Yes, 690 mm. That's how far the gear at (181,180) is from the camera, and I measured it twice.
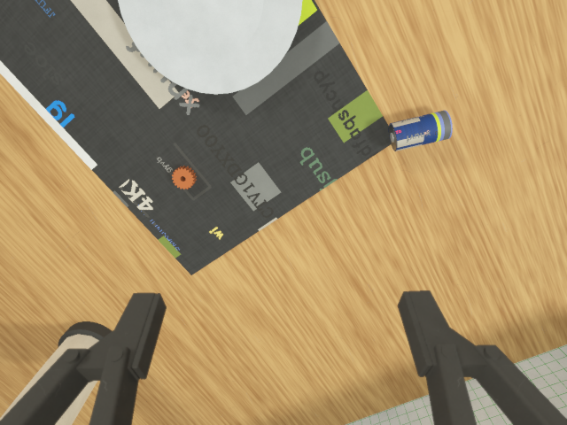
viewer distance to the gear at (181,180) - 690 mm
